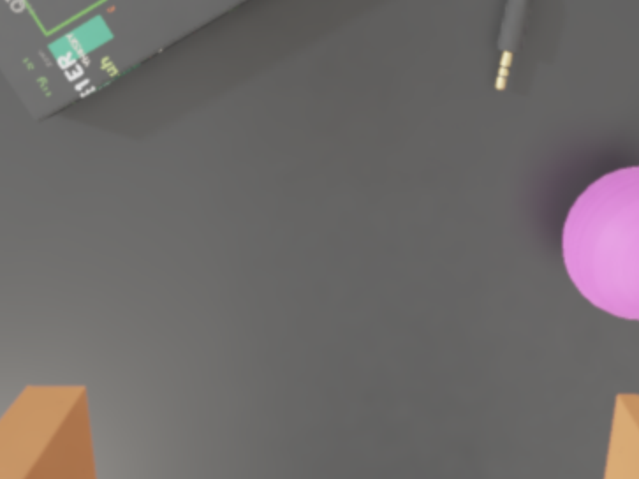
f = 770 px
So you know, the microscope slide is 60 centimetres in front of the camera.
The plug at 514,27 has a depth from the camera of 27.9 centimetres.
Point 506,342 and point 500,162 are 7.9 centimetres apart.
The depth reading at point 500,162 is 30.4 centimetres.
